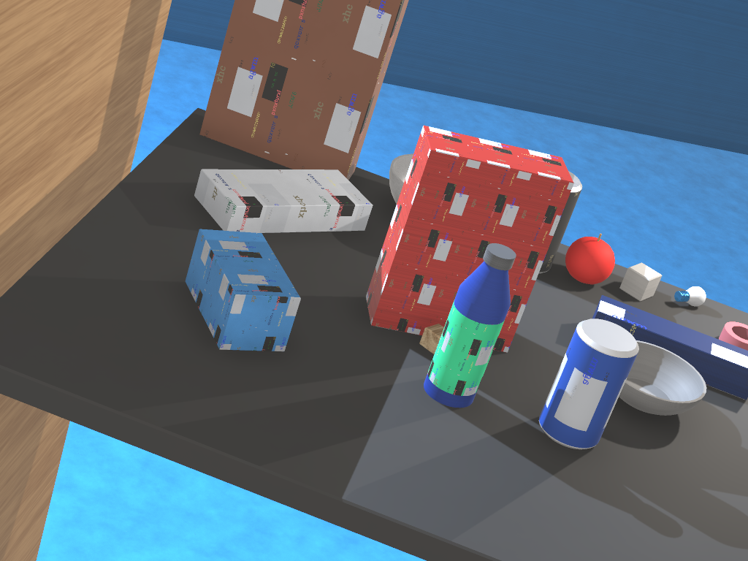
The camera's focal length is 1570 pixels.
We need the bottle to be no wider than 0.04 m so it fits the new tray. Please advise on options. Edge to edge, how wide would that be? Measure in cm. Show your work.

Depth: about 156.5 cm
Opposite edges: (448, 315), (498, 334)
Size in pixels = sqrt((498 - 448)^2 + (334 - 315)^2) = 53 px
Actual size = depth * size in pixels / focal length = 156.5 * 53 / 1570 = 5.3 cm
